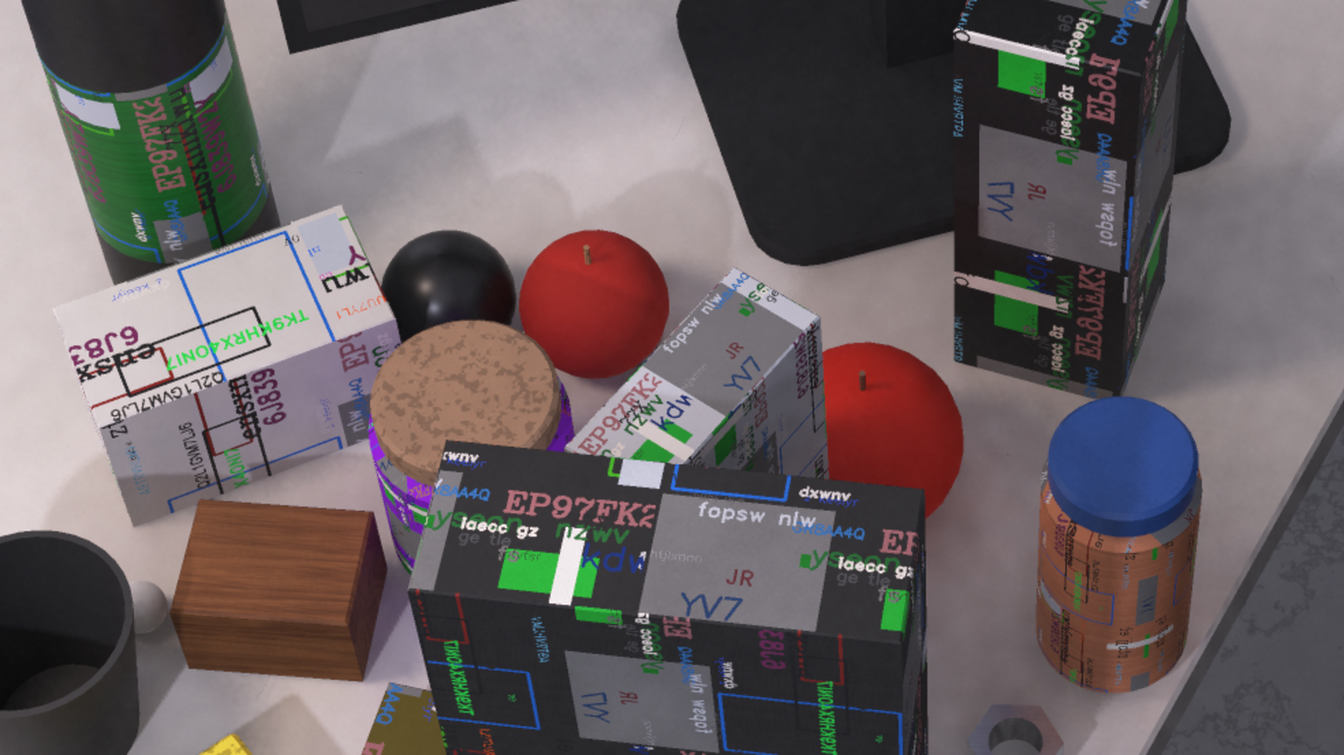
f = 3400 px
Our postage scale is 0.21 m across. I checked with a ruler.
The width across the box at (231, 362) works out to 0.12 m.
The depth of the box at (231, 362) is 1.35 m.
